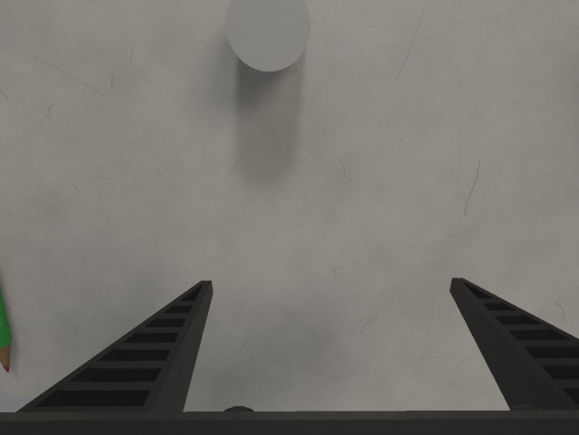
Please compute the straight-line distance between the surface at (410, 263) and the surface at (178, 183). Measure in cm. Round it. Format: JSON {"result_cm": 10}
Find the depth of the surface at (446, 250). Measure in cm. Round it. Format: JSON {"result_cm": 16}
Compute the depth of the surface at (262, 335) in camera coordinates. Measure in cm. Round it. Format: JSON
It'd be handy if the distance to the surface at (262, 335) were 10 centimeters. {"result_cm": 18}
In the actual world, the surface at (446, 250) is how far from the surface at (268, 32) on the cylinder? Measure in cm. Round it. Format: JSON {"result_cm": 11}
